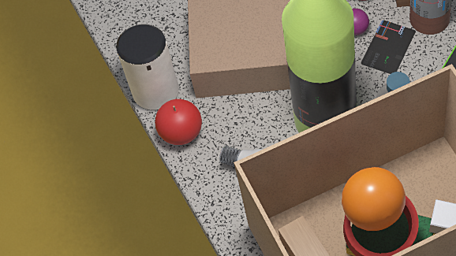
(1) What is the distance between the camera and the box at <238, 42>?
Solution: about 1.53 metres
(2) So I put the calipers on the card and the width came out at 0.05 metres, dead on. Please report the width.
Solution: 0.05 metres
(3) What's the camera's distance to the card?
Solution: about 1.54 metres
